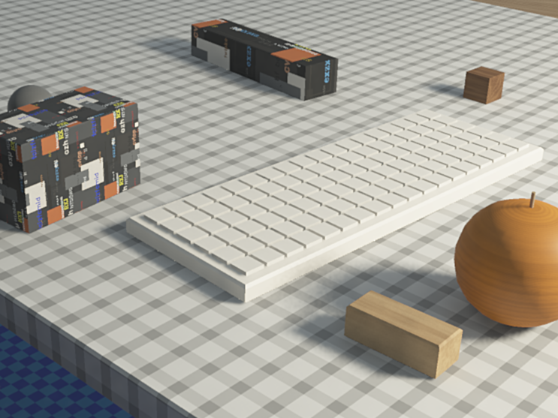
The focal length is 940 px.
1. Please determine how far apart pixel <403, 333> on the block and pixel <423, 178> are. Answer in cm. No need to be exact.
23 cm
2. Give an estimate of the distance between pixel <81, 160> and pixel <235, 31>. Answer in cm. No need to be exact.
39 cm
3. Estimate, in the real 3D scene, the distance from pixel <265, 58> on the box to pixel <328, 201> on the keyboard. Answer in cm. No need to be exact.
32 cm
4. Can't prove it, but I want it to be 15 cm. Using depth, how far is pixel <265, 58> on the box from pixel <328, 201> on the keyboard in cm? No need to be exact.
32 cm
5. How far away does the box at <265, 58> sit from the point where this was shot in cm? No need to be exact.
99 cm
